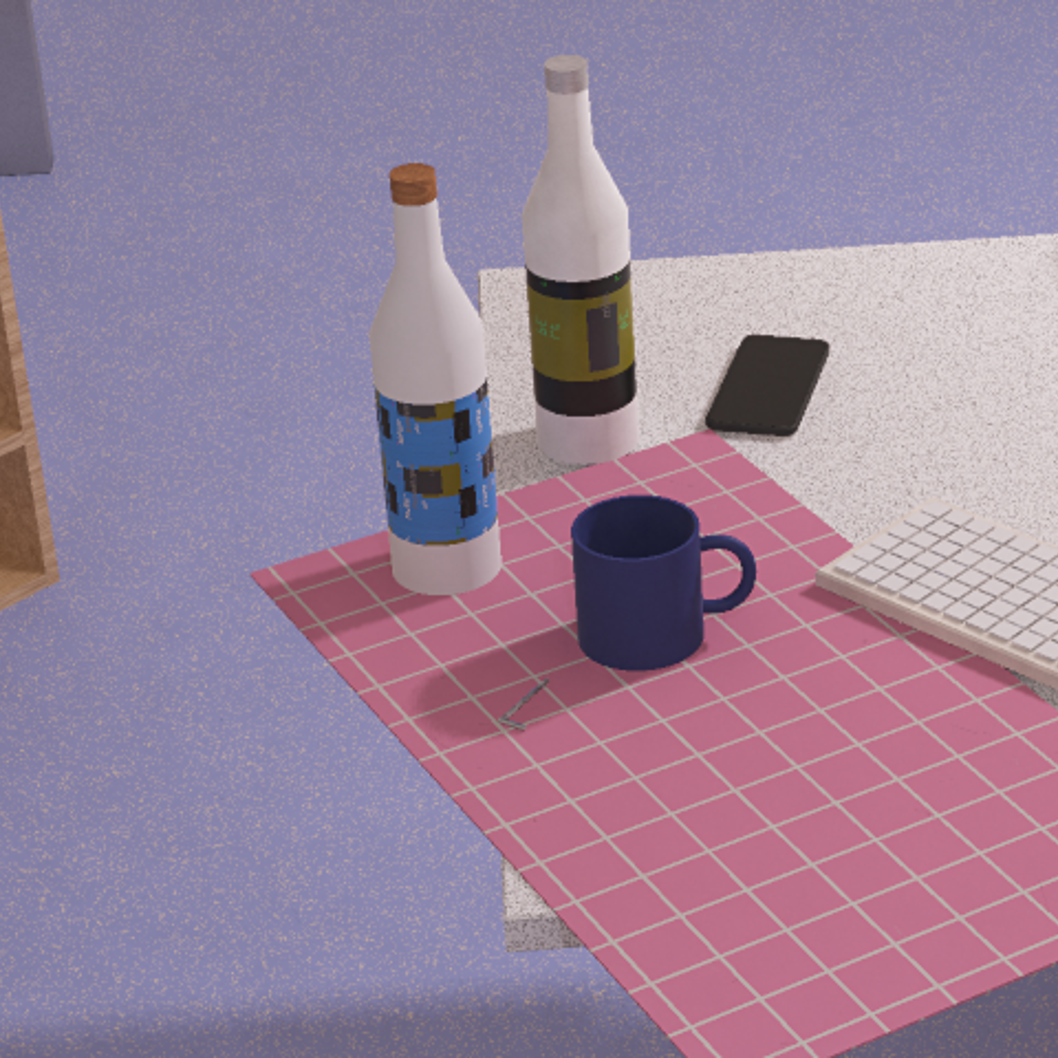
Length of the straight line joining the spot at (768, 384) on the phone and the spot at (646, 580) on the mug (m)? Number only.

0.39

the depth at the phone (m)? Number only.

2.46

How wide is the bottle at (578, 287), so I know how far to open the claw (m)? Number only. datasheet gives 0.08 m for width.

0.08

